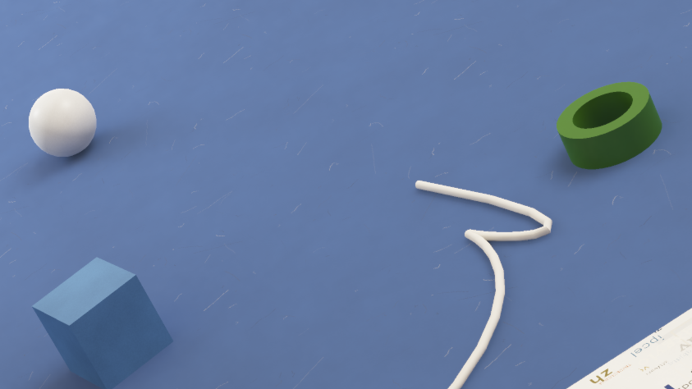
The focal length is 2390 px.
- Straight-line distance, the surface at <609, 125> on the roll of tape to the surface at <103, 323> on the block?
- 275 millimetres
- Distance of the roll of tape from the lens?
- 1192 millimetres
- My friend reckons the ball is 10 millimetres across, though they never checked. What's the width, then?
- 42 millimetres
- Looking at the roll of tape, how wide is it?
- 48 millimetres
